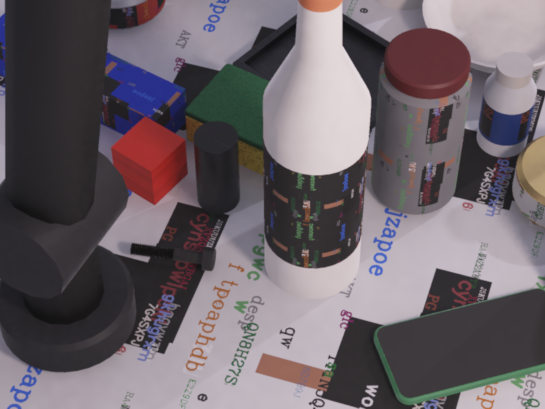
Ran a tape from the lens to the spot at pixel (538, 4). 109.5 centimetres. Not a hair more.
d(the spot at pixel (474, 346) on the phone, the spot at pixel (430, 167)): 12 centimetres.
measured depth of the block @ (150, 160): 96.3 centimetres.
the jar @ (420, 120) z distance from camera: 90 centimetres.
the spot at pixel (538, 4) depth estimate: 109.5 centimetres.
